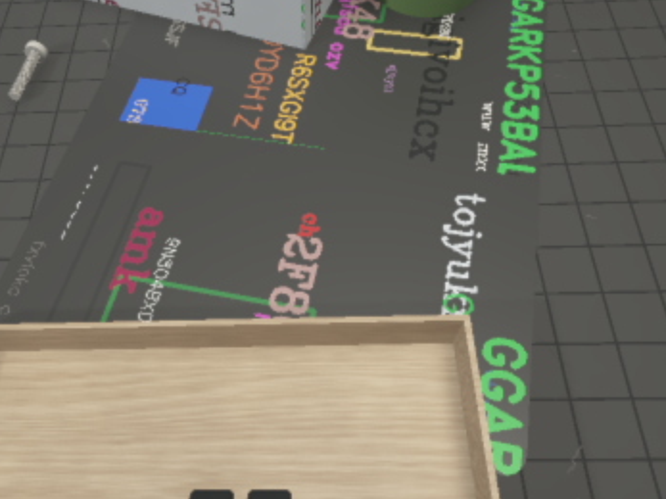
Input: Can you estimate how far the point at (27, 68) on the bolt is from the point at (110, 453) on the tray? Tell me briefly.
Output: Roughly 8.5 inches in a straight line.
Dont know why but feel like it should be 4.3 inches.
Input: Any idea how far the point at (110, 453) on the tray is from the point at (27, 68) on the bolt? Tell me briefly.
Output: Roughly 8.5 inches in a straight line.
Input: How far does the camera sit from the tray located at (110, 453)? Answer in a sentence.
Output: It's roughly 8.5 inches from the lens.
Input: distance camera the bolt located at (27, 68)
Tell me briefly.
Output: Around 12.5 inches.
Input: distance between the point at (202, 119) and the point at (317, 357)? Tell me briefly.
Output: About 5.6 inches apart.
